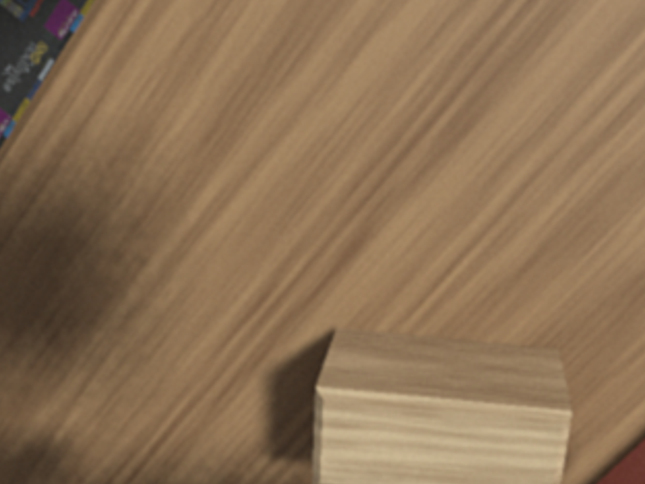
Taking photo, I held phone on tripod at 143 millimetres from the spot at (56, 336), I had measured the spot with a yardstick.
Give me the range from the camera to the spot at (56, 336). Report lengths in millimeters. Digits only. 143
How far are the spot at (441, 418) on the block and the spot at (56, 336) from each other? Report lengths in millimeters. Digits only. 64
